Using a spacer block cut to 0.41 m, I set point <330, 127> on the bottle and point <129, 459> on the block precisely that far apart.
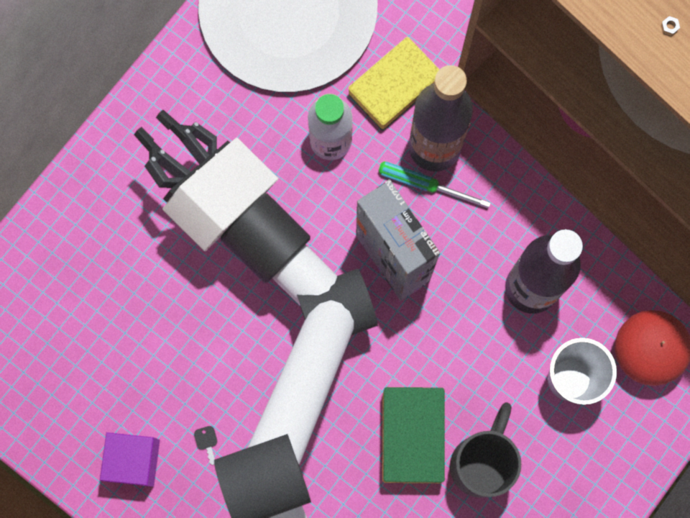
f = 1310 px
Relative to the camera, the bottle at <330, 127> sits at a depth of 1.4 m.
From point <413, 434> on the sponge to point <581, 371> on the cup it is 0.2 m.
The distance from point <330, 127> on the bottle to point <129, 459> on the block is 0.41 m.
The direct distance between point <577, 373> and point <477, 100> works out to 0.33 m.
